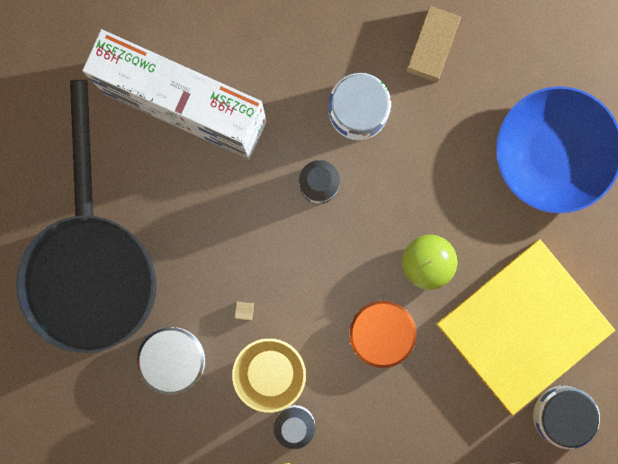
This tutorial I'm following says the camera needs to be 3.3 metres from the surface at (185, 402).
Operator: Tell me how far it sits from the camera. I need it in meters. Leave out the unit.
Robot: 2.93
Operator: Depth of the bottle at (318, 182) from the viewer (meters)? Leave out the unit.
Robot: 2.82
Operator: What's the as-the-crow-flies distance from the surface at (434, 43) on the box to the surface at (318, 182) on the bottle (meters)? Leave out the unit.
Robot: 0.24
